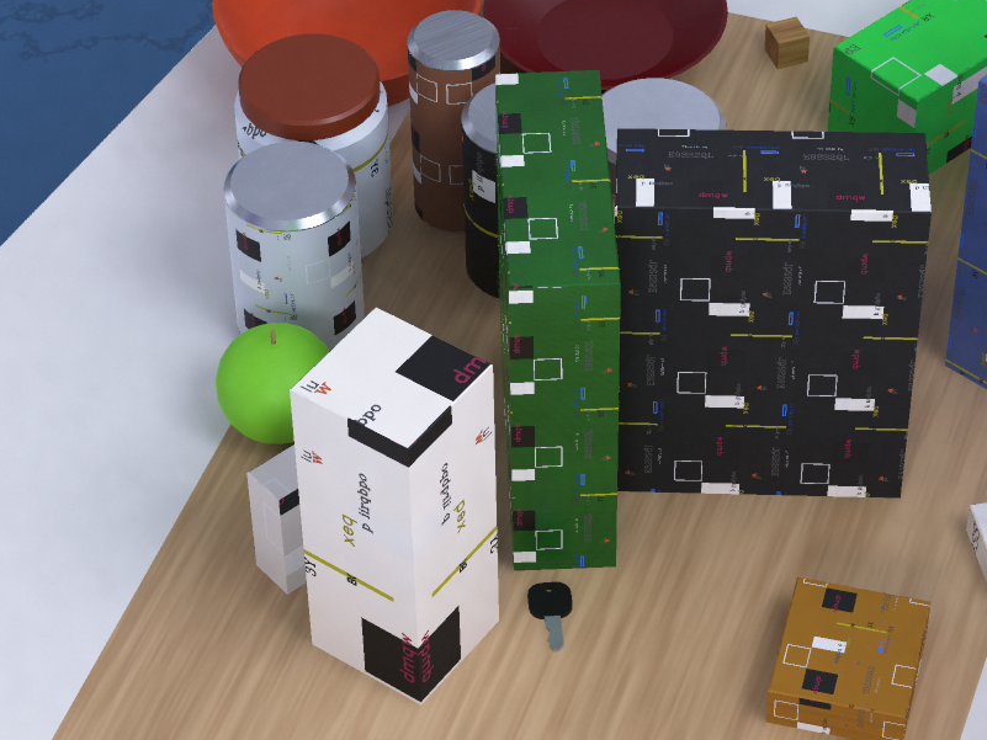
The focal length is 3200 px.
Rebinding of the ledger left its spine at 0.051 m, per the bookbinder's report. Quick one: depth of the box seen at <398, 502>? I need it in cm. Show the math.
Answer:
Actual size ≈ 9.9 cm
Opposite edges: (301, 508), (496, 504)
Apparent size = √((496 - 301)² + (508 - 504)²) = 195 px
Distance from the camera = focal length · actual size / apparent size = 3200 · 9.9 / 195 = 162.5 cm
